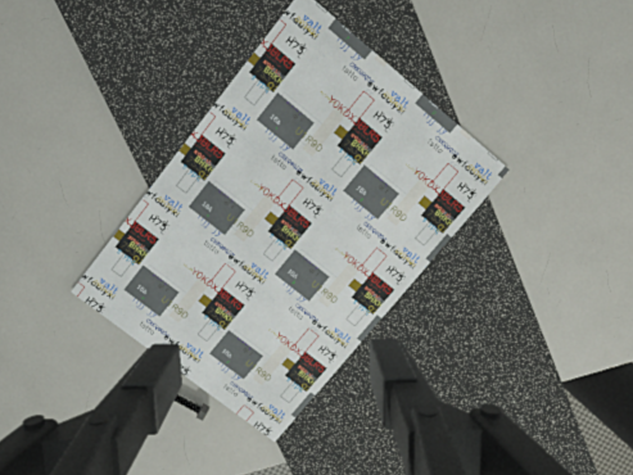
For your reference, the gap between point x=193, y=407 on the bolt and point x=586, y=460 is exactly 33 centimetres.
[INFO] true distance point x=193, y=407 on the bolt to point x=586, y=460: 33 centimetres
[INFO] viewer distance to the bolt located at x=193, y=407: 40 centimetres
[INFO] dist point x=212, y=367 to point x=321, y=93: 23 centimetres
